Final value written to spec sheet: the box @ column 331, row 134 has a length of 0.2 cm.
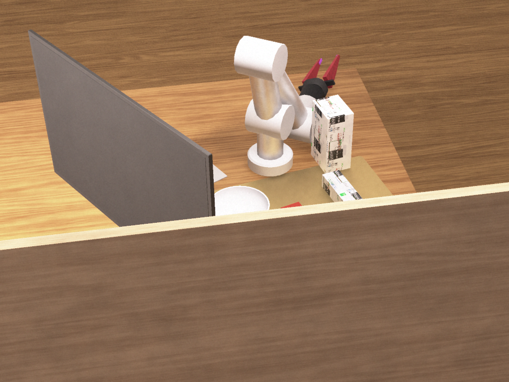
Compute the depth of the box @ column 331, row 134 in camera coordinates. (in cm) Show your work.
0.2 cm can't be right, so I'll go by the picture.
Physical size ≈ 18.1 cm
Endpoints: (331, 172), (333, 95)
Size in pixels = sqrt((333 - 331)^2 + (172 - 95)^2) = 77 px
Focal length ≈ 910 px
Depth = focal length * physical size / size in pixels = 910 * 18.1 / 77 = 213.9 cm
